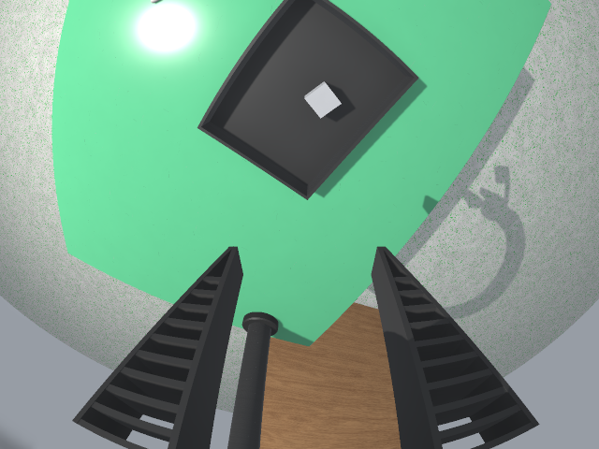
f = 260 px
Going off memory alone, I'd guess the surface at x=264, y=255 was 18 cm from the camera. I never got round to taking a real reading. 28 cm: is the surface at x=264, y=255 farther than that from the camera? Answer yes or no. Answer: Yes.
